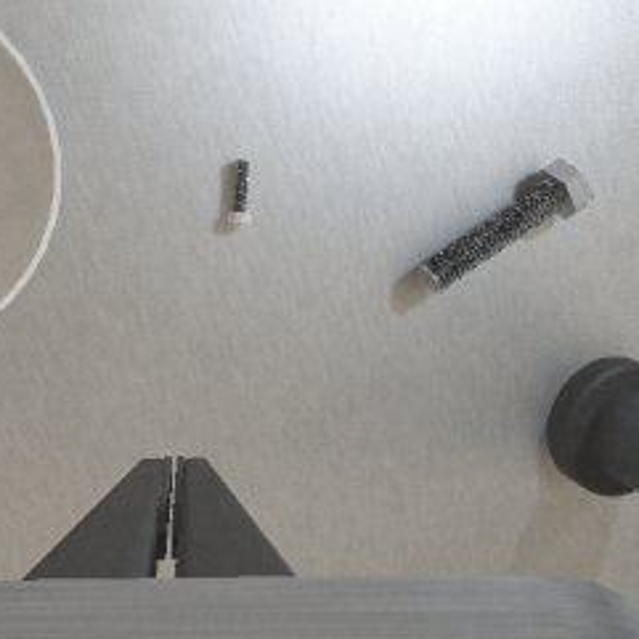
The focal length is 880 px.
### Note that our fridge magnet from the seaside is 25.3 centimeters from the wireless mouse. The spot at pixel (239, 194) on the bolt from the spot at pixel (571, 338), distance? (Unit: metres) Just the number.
0.244

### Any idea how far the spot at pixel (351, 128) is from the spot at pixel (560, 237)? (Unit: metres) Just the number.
0.157

